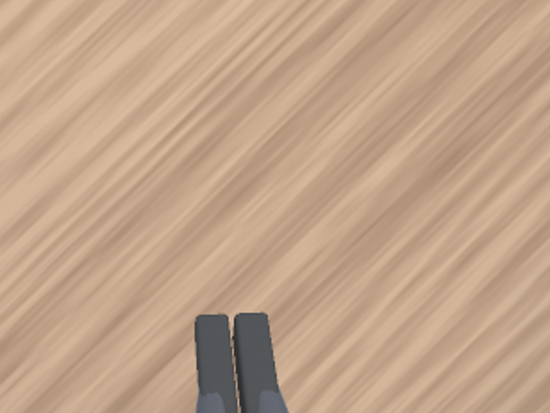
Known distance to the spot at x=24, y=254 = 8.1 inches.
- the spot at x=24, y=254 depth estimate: 8.1 inches
